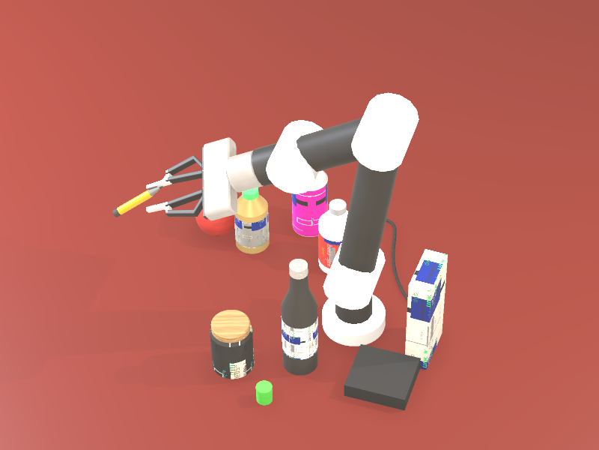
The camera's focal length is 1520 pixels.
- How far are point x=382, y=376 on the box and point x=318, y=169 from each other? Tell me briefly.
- Approximately 1.2 feet.
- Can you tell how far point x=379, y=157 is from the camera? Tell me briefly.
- About 7.6 feet.
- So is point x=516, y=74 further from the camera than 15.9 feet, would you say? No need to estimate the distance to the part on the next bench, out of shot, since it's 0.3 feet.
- No
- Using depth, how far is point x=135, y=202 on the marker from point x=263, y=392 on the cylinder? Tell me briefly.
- roughly 1.3 feet
